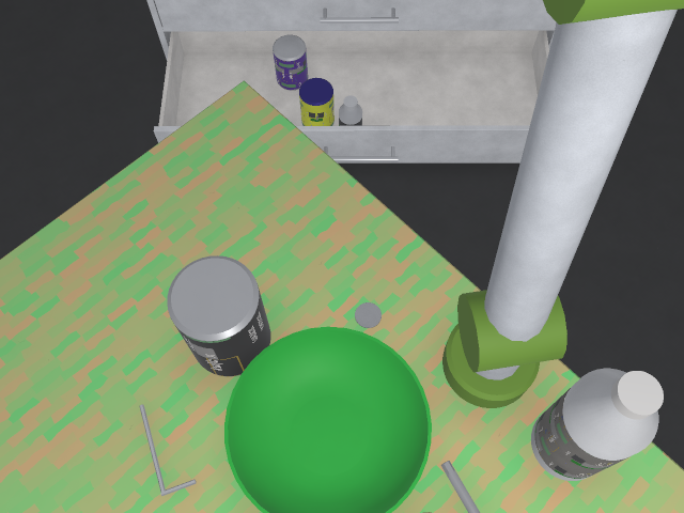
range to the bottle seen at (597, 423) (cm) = 50.7
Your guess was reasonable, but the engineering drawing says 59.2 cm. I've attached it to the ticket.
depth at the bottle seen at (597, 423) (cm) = 59.2
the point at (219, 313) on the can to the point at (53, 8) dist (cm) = 180.3
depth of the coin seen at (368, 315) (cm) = 80.3
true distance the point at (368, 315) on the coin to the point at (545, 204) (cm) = 35.4
